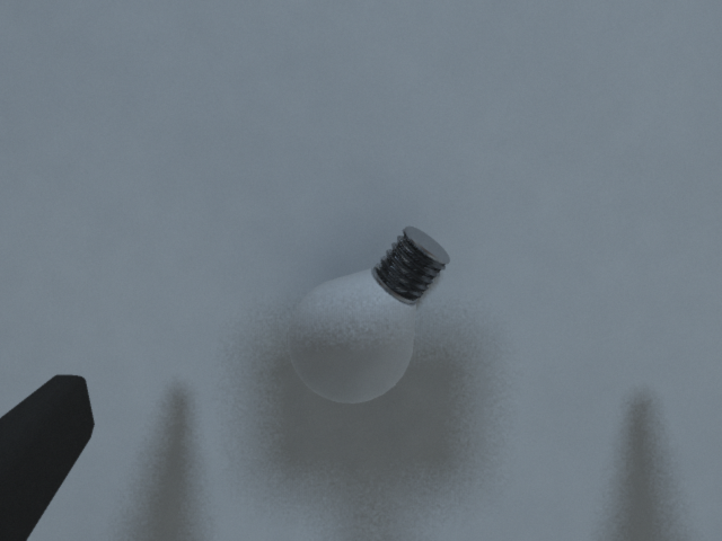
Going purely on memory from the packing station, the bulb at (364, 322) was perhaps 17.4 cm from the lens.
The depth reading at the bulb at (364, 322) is 12.5 cm.
